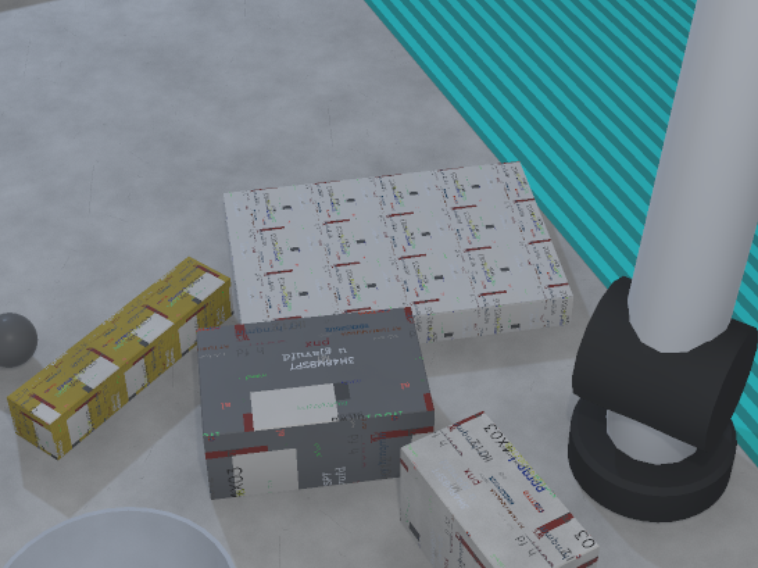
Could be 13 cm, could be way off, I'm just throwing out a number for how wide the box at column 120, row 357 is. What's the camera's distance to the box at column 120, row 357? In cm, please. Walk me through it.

Physical size ≈ 5.6 cm
Endpoints: (99, 325), (147, 386)
Size in the image = √((147 − 99)² + (386 − 325)²) = 78 px
Focal length ≈ 1450 px
Distance from the camera = focal length × physical size ÷ size in the image = 1450 × 5.6 ÷ 78 = 104.1 cm
